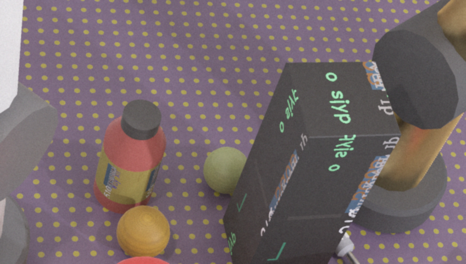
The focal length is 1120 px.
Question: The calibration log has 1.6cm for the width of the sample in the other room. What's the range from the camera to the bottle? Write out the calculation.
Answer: True span ≈ 4.8 cm
Endpoints: (101, 149), (160, 163)
Apparent span = √((160 − 101)² + (163 − 149)²) = 61 px
Distance from the camera = focal length × true span / apparent span = 1120 × 4.8 / 61 = 88.1 cm
